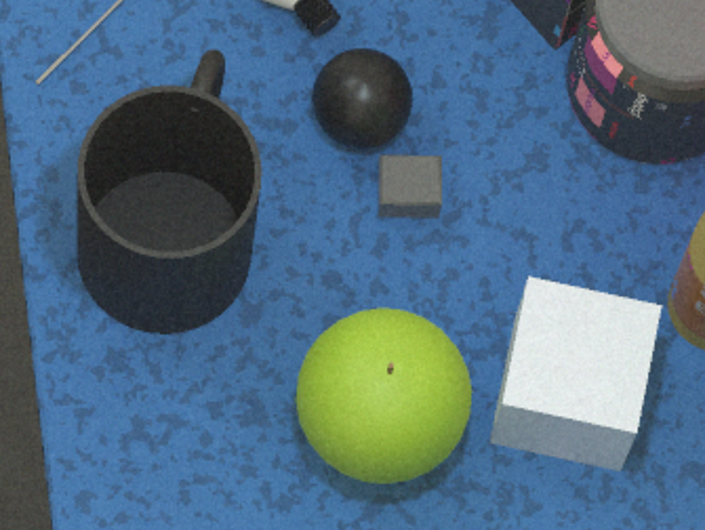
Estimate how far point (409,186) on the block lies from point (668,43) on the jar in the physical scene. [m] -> 0.15 meters
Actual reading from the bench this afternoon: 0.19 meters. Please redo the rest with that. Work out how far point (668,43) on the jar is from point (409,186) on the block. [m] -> 0.19 meters
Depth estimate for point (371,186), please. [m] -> 2.67 meters
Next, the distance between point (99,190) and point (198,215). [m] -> 0.06 meters
